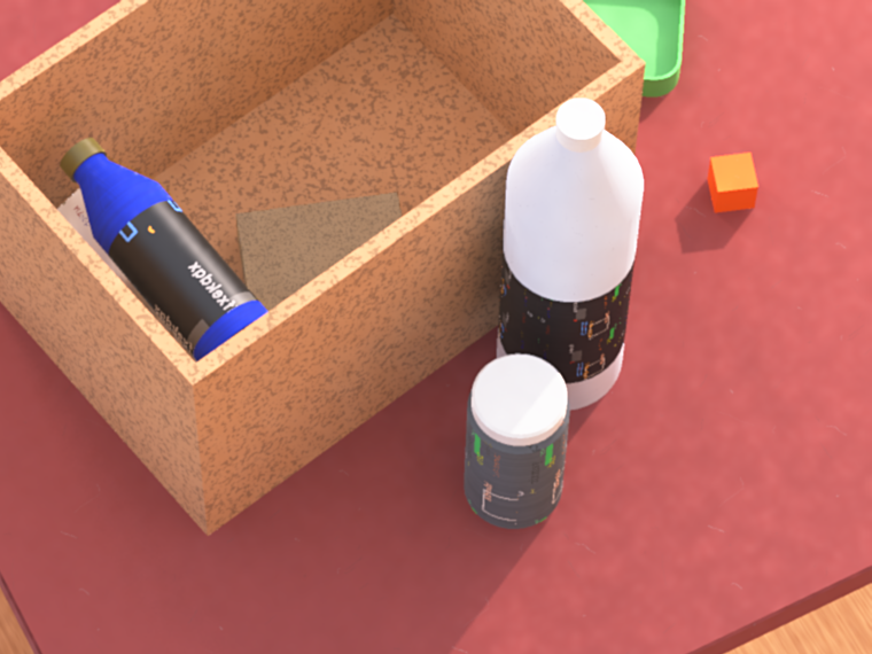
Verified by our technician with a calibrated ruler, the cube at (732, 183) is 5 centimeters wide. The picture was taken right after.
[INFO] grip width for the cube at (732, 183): 5 centimeters.
